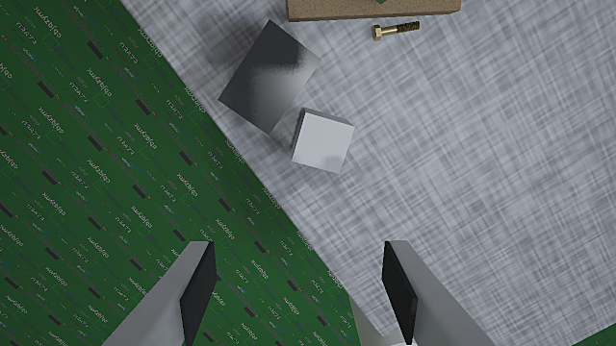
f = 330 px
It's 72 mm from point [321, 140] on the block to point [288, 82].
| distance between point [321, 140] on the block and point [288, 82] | 72 mm |
